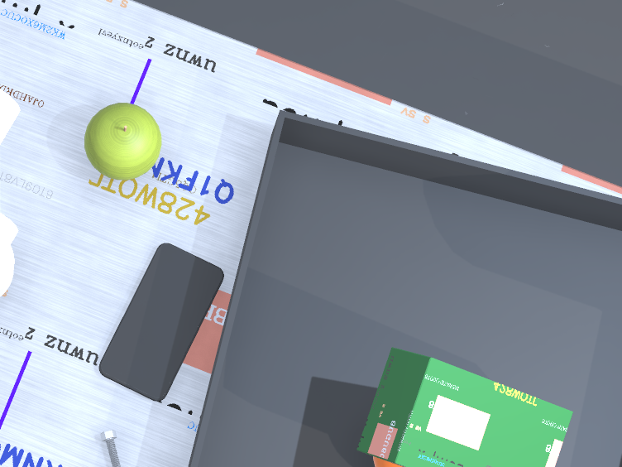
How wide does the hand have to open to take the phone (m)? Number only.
0.07
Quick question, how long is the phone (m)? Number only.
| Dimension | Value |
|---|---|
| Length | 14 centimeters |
0.14
